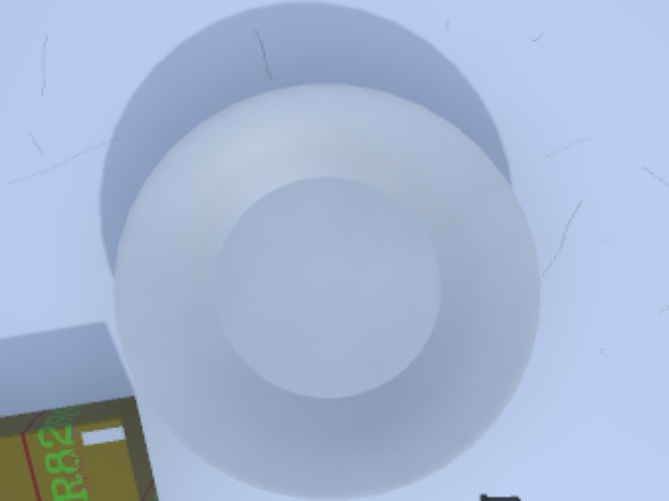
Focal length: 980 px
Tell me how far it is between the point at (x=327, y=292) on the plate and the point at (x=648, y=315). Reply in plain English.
0.112 metres or so.
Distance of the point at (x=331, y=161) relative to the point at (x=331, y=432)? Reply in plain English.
Somewhere around 0.094 metres.
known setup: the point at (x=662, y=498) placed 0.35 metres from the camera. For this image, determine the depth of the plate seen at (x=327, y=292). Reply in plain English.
0.335 metres.
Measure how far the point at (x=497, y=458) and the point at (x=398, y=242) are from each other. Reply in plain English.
I get 0.087 metres.
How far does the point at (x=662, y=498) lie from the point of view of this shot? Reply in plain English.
Depth: 0.35 metres.
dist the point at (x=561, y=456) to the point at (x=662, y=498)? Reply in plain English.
0.04 metres
